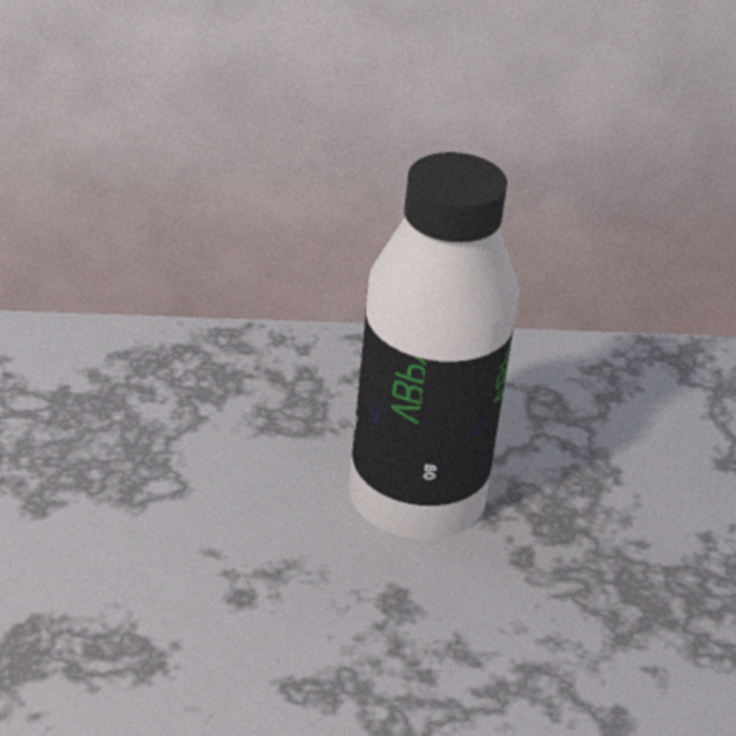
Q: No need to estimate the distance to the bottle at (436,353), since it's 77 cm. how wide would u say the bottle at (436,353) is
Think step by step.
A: Distance = 77.0 cm (given)
Edge pixels: (364, 334), (508, 356)
Size in the image = √((508 - 364)² + (356 - 334)²) = 146 px
Focal length ≈ 1860 px
Physical size = distance · size in the image / focal length = 77.0 · 146 / 1860 = 6.0 cm
